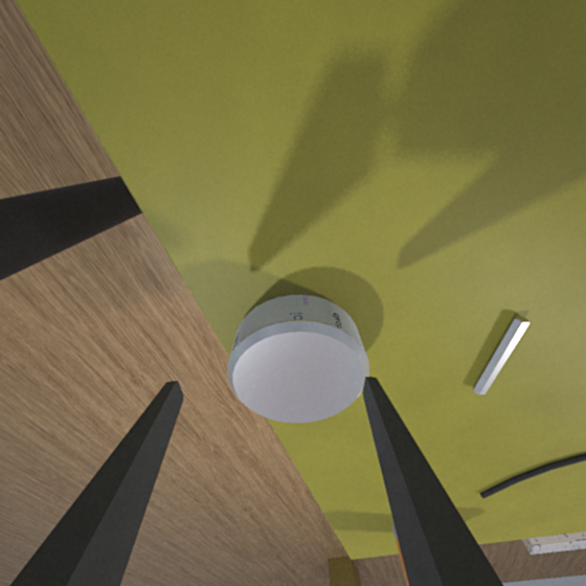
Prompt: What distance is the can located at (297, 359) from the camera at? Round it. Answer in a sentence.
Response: Measured from the camera, the can located at (297, 359) is 14 centimetres away.

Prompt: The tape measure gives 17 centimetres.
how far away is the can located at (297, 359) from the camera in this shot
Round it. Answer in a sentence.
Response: The z-distance from the camera to the can located at (297, 359) is 17 centimetres.

